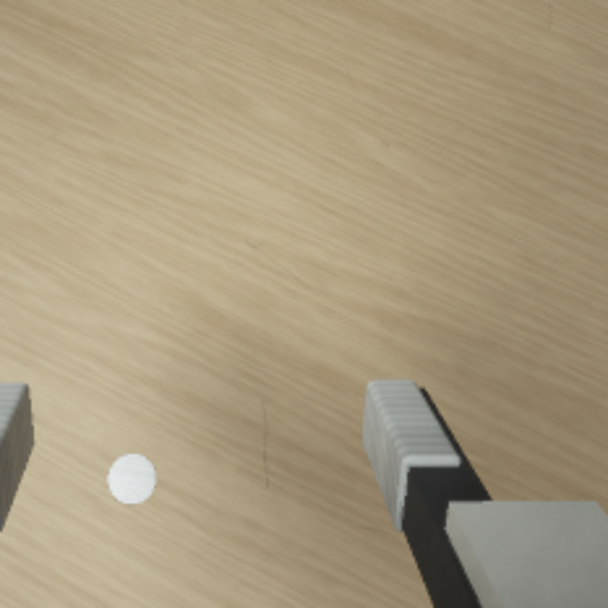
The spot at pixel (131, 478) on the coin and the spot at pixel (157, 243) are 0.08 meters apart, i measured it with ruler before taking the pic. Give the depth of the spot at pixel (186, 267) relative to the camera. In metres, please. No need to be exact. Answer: 0.24 meters
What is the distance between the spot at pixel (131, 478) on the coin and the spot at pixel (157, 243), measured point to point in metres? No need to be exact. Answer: 0.08 meters
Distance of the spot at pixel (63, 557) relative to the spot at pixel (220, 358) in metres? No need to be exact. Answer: 0.08 meters
